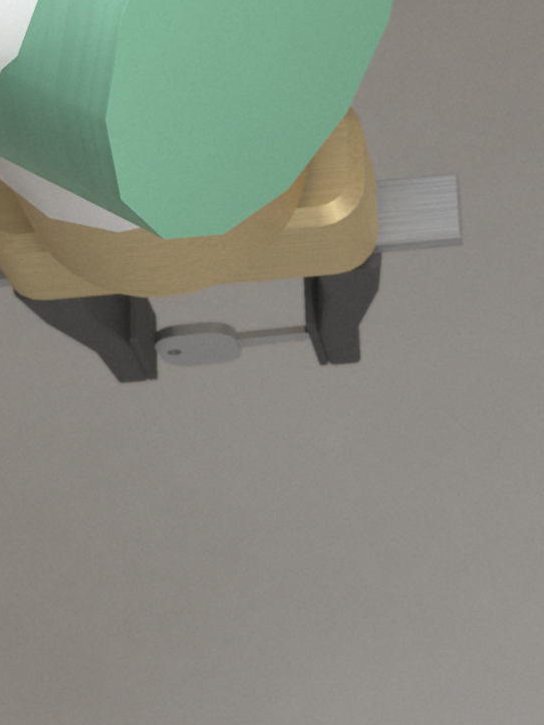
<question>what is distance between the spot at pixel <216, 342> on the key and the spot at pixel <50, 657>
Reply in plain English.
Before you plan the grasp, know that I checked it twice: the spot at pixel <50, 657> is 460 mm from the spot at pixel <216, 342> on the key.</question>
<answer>From the spot at pixel <216, 342> on the key to the spot at pixel <50, 657> it is 460 mm.</answer>
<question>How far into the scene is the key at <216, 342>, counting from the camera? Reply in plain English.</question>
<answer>Seen from the camera, the key at <216, 342> lies at a depth of 834 mm.</answer>
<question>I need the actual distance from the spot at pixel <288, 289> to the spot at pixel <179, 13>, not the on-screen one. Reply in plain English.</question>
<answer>A straight line from the spot at pixel <288, 289> to the spot at pixel <179, 13> would be 902 mm long.</answer>
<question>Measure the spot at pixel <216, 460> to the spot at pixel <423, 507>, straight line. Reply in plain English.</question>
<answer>The Euclidean distance from the spot at pixel <216, 460> to the spot at pixel <423, 507> measures 96 mm.</answer>
